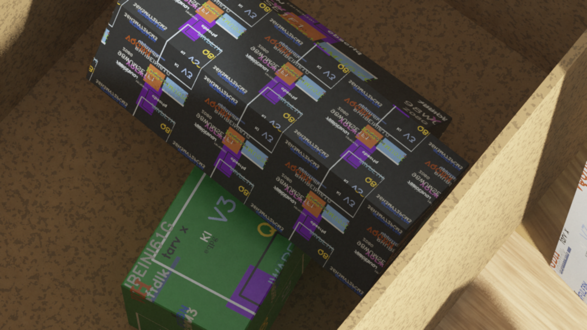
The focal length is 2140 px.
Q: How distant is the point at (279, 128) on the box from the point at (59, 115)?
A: Approx. 22 centimetres
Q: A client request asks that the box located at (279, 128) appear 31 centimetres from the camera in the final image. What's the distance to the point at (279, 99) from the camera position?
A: Approx. 118.5 centimetres
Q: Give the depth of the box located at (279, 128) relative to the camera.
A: Approx. 117.1 centimetres
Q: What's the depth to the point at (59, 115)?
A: Approx. 134.1 centimetres
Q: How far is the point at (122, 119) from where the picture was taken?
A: Approx. 134 centimetres
